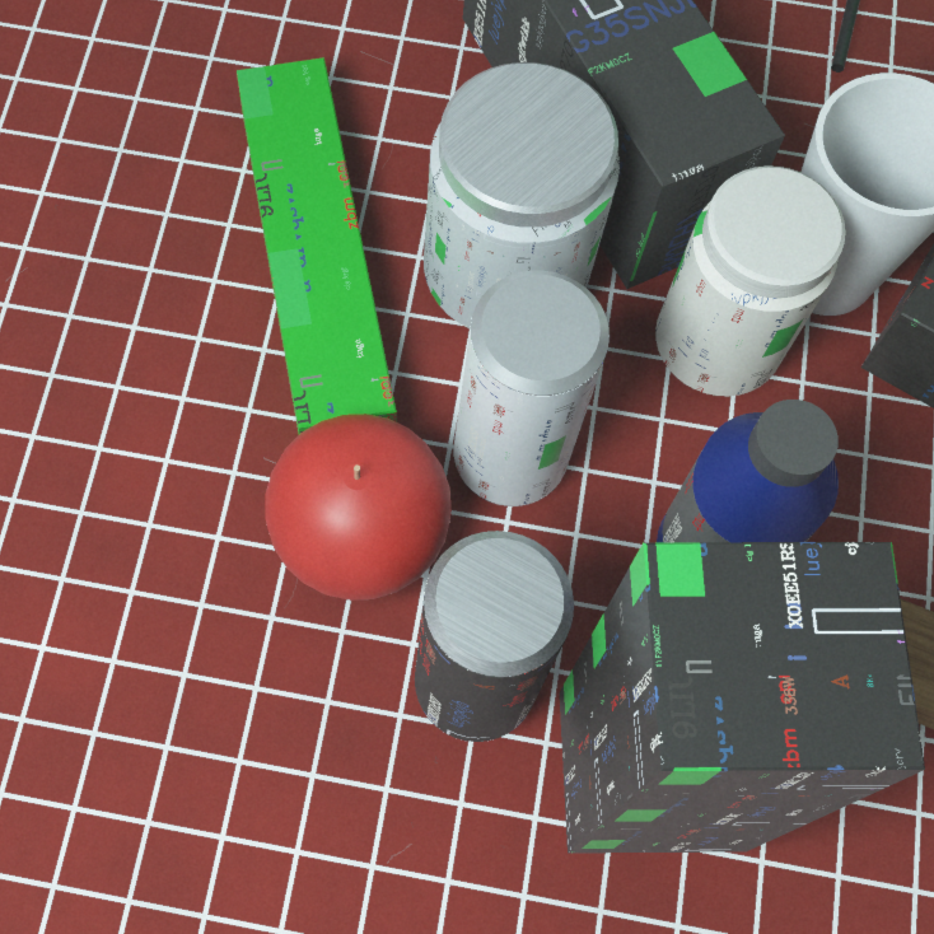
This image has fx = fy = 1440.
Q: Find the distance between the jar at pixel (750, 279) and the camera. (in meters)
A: Roughly 0.58 m from the viewpoint.
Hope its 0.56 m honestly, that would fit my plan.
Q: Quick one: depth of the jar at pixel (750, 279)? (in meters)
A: I'd say 0.58 m.
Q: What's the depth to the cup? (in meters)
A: Somewhere near 0.66 m.
